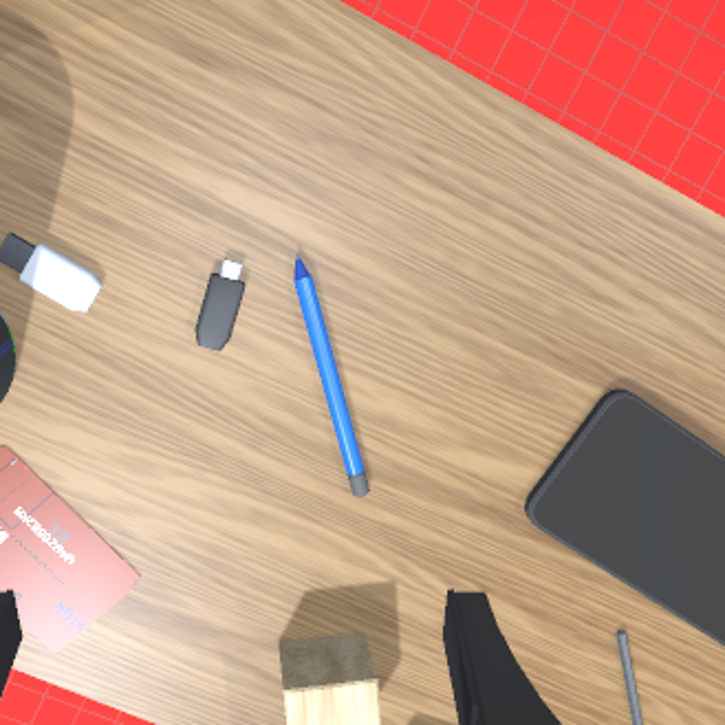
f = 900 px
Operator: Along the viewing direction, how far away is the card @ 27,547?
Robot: 380mm
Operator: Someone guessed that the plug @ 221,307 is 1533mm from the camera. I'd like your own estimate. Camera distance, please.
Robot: 362mm
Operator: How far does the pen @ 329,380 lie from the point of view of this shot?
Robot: 375mm
